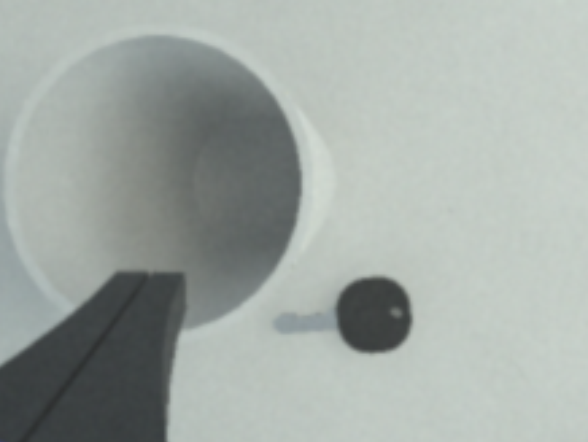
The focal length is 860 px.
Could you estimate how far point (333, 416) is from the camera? 331mm from the camera.
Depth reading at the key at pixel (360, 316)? The camera is 323mm from the key at pixel (360, 316).
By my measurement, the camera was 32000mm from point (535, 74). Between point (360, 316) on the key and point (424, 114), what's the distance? About 79mm apart.
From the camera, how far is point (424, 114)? 318mm from the camera.
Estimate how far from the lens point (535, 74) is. I think there's been a mix-up: it looks like 309mm, not 32000mm.
